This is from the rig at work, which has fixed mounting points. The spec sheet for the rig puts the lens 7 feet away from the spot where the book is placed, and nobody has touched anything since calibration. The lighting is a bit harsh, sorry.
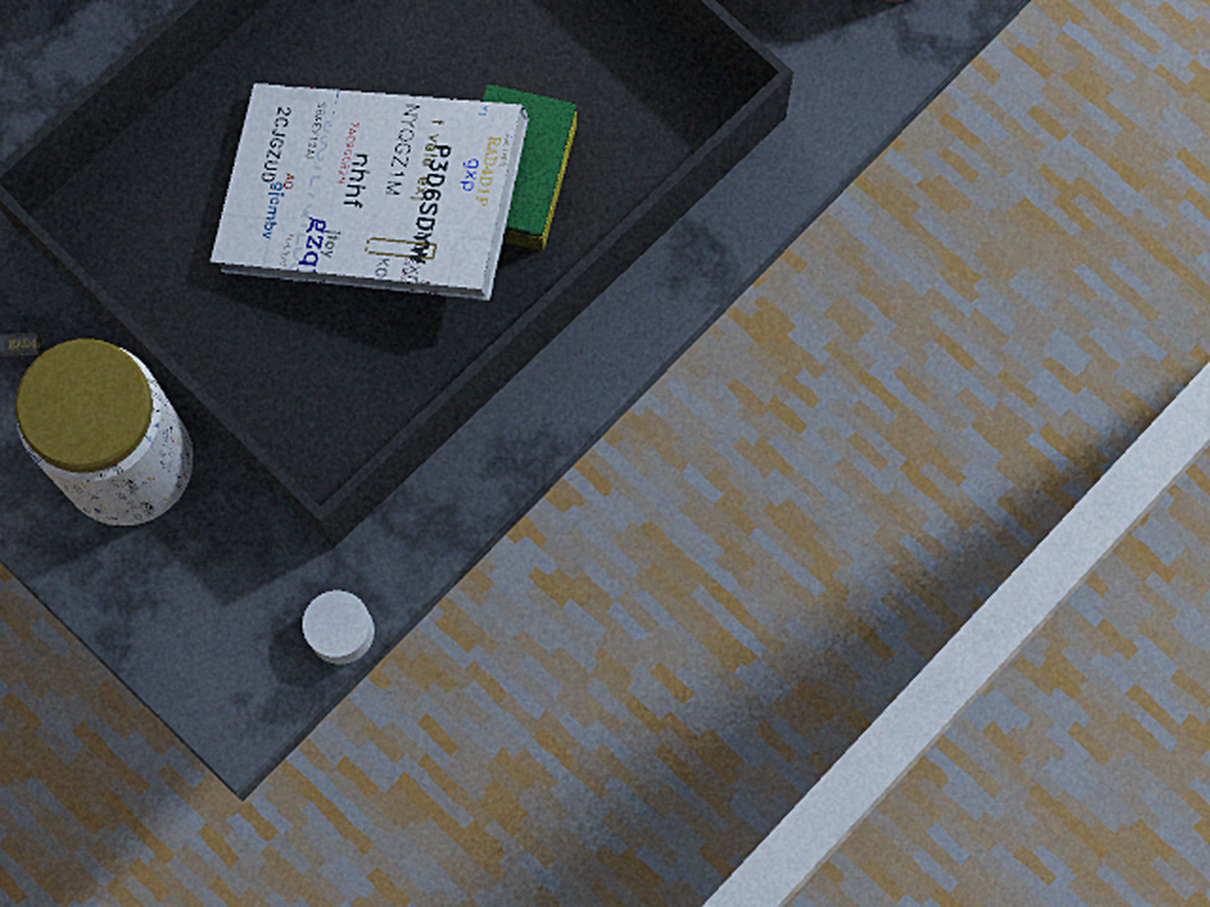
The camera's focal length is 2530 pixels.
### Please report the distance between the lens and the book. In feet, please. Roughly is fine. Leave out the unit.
7

